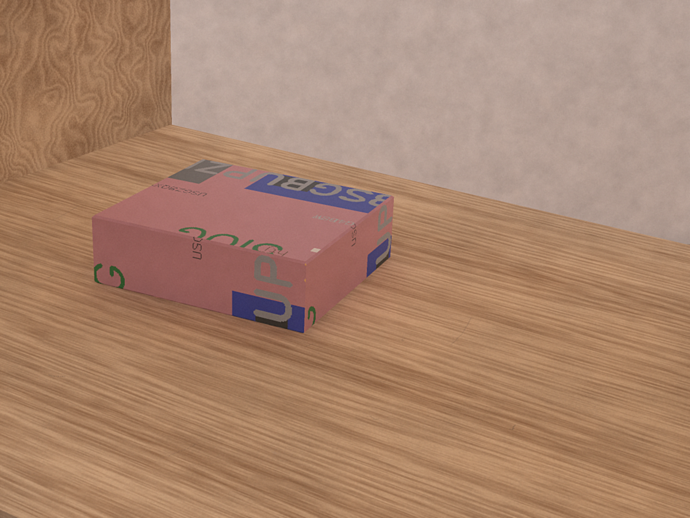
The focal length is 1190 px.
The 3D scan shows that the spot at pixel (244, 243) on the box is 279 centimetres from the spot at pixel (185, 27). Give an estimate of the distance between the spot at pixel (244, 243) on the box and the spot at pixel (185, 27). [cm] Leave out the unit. 279
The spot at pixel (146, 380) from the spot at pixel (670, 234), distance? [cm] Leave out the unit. 308.1
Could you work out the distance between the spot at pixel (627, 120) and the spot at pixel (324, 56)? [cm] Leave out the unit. 82.8
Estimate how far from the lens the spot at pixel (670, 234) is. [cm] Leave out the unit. 330
